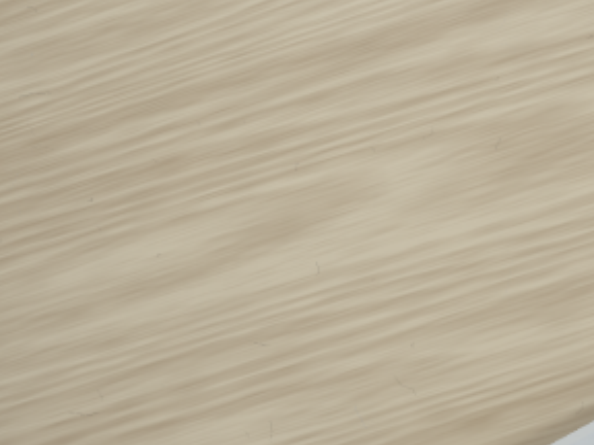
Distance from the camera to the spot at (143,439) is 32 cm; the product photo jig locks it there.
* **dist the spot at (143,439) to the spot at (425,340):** 12 cm
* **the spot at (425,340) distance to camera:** 29.7 cm
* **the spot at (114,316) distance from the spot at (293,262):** 7.8 cm
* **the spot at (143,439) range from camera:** 32 cm
